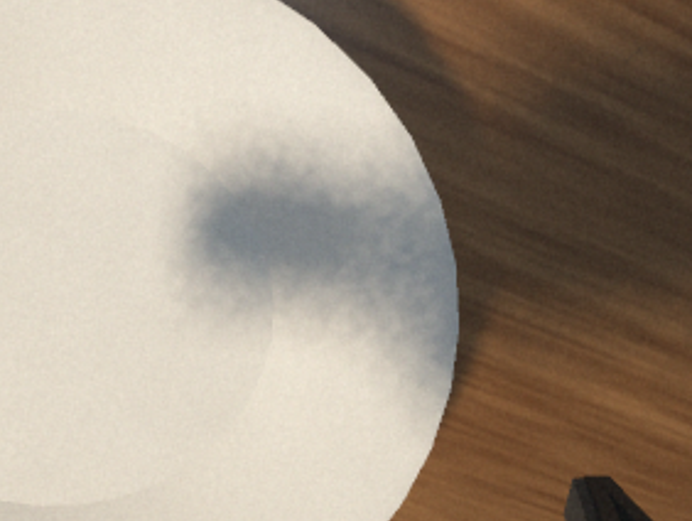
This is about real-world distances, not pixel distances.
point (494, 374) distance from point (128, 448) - 7.6 cm
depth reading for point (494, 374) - 20.1 cm
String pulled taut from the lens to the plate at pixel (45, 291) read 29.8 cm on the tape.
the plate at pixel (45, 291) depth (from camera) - 29.8 cm
